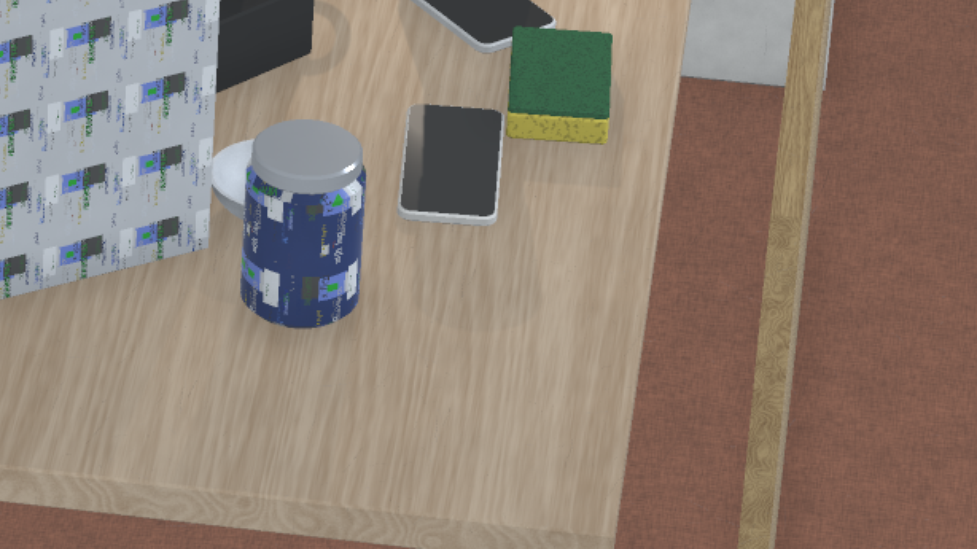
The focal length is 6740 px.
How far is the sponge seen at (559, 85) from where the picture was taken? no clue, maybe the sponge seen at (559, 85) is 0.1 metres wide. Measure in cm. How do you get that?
Real size ~ 7.3 cm
Edge pixels: (509, 82), (610, 88)
Apparent size = sqrt((610 - 509)**2 + (88 - 82)**2) = 101 px
Distance = focal length * real size / apparent size = 6740 * 7.3 / 101 = 487.1 cm
